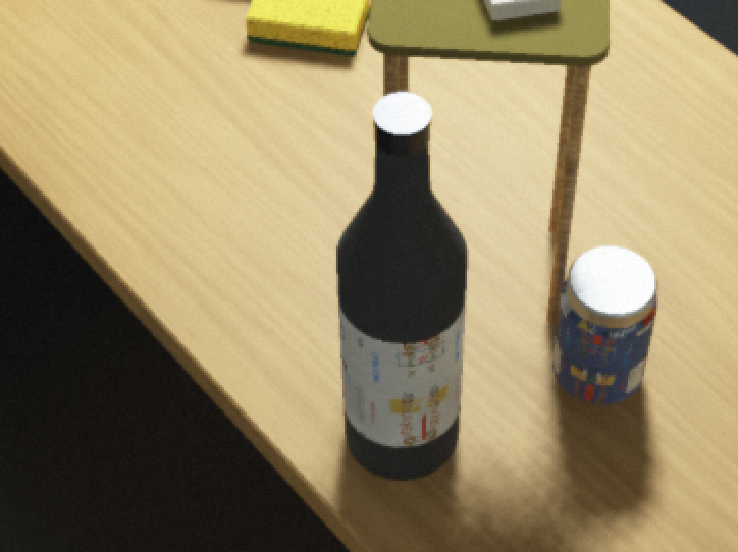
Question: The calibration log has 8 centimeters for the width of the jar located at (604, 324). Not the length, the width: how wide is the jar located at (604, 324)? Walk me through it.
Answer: Actual span = 8.0 cm (your figure)
Answer: 8.0 cm
